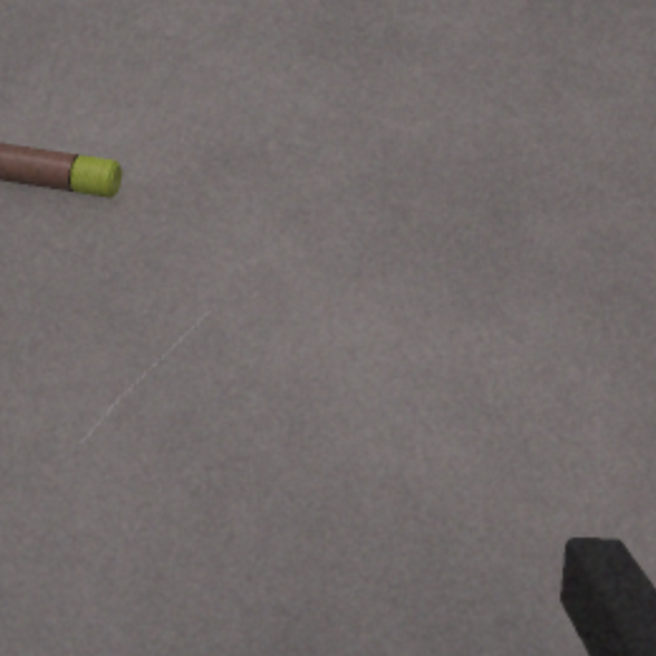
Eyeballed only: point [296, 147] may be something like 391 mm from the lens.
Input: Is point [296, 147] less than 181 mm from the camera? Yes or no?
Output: No.
